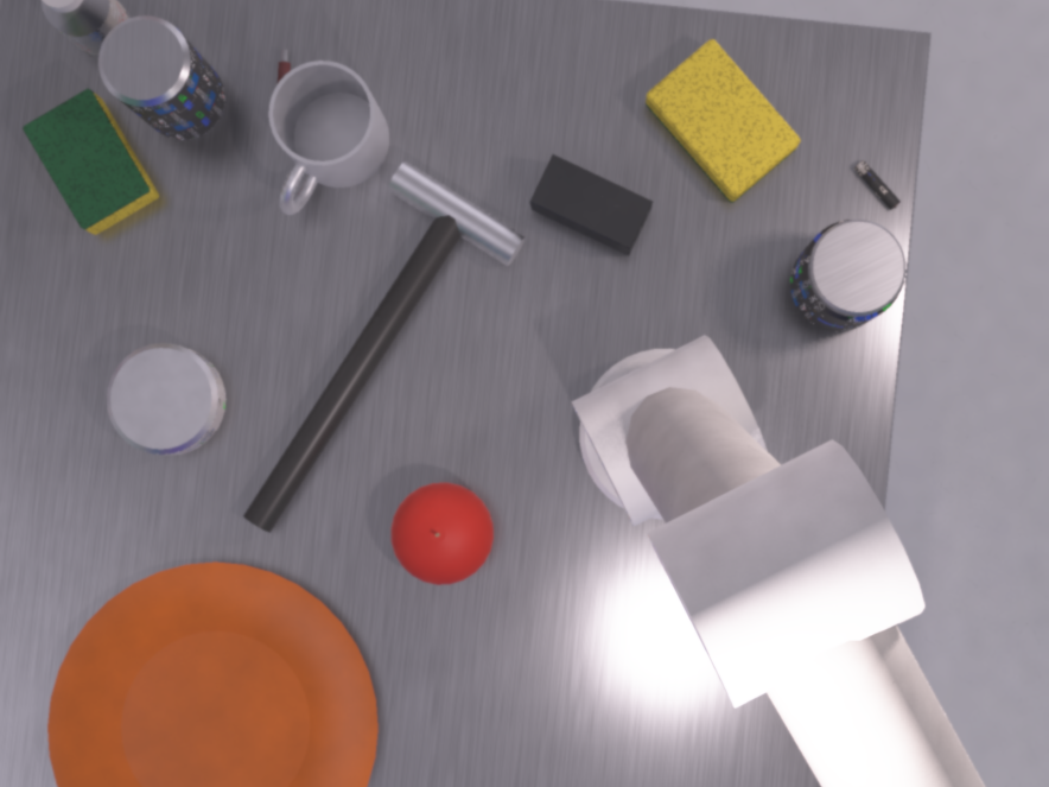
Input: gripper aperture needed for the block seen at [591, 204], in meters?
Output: 0.05m
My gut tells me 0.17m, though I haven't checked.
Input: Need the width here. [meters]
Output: 0.05m
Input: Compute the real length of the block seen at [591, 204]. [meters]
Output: 0.09m
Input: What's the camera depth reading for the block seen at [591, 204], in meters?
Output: 1.27m
